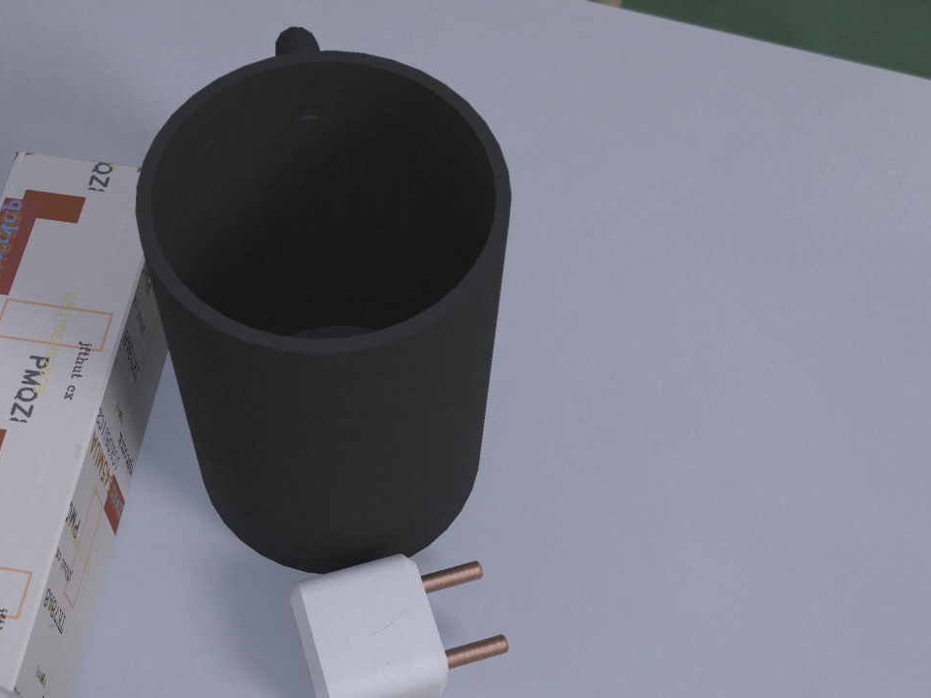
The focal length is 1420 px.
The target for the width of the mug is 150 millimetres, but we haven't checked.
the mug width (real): 70 millimetres
